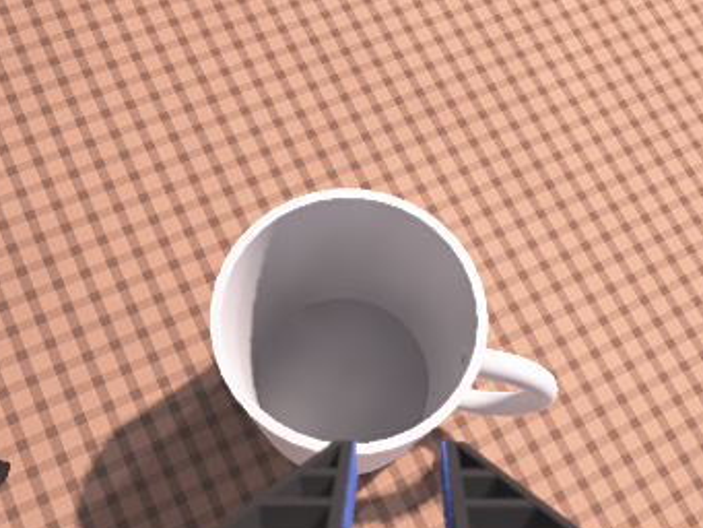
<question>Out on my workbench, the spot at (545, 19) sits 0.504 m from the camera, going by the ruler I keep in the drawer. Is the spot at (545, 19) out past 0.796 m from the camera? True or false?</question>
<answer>False</answer>
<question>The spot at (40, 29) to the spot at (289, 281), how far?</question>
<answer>~0.269 m</answer>
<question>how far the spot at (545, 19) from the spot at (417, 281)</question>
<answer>~0.271 m</answer>
